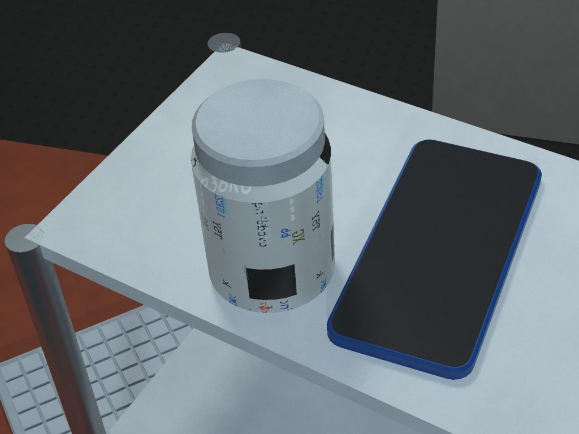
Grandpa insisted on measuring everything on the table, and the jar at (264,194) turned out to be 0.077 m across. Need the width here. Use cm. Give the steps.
True span = 7.7 cm (your figure)
So the width is 7.7 cm.
